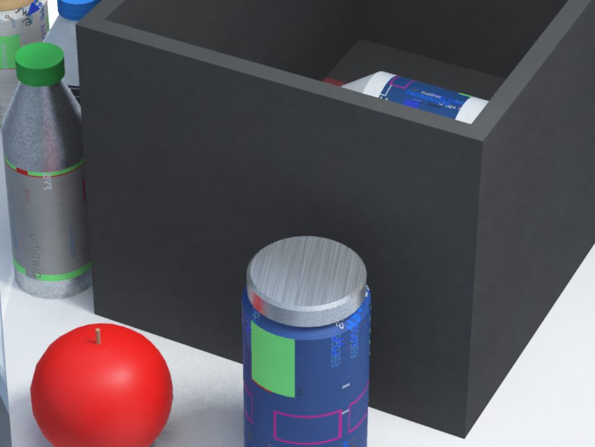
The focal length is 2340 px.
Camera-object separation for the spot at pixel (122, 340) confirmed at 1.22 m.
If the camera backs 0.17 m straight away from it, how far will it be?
1.39 m
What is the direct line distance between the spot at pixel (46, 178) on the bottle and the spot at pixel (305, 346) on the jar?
0.22 m
